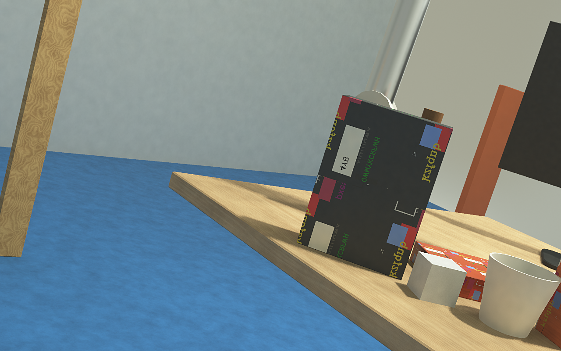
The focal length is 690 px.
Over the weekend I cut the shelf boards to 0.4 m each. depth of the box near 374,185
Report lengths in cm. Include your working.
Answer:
Real size ~ 15.3 cm
Edges: (320, 168), (427, 203)
Apparent size = sqrt((427 - 320)**2 + (203 - 168)**2) = 113 px
Distance from the camera = focal length * real size / apparent size = 690 * 15.3 / 113 = 93.4 cm
